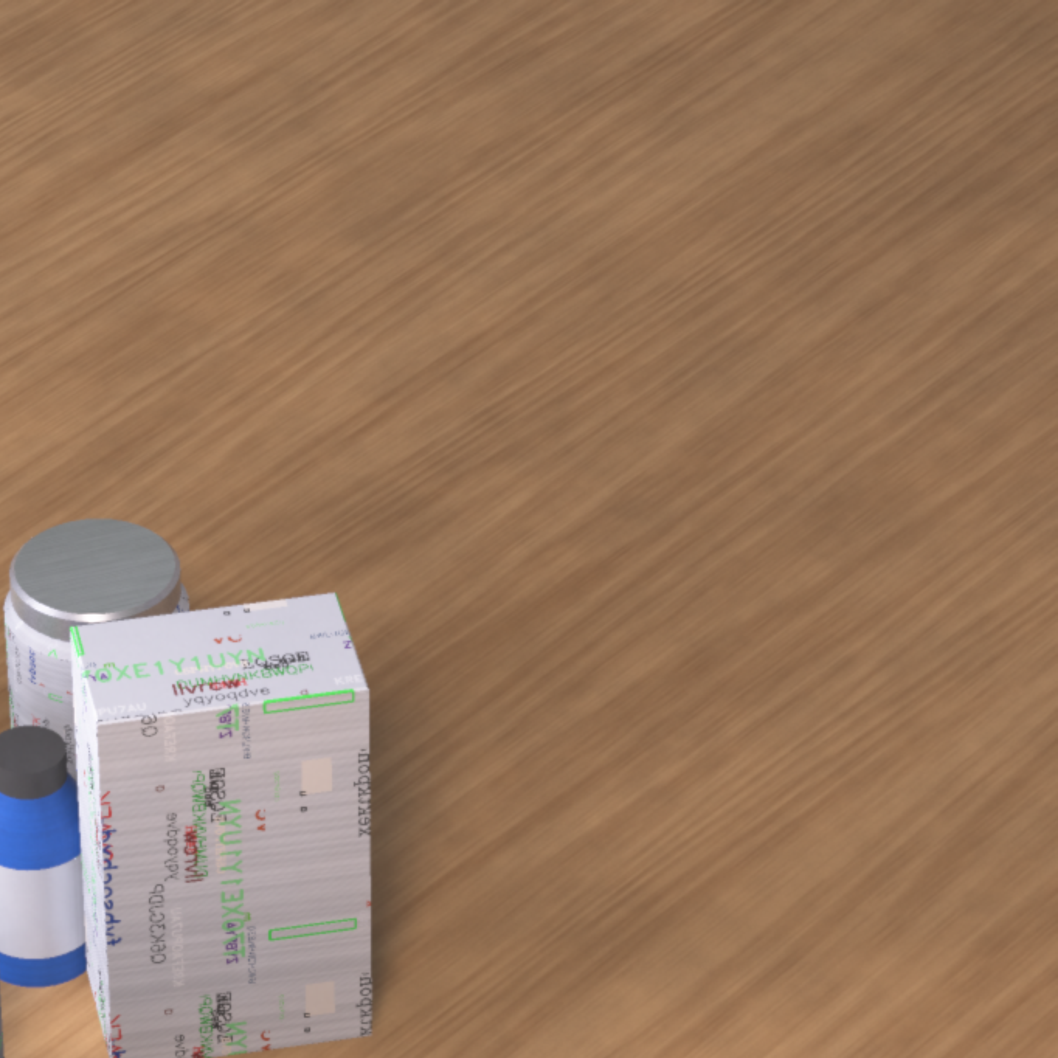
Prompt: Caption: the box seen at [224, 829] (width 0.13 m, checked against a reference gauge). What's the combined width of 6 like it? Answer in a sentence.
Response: That would be 0.78 m.

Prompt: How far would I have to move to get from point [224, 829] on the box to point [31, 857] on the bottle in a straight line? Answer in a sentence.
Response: Point [224, 829] on the box and point [31, 857] on the bottle are 0.12 m apart.

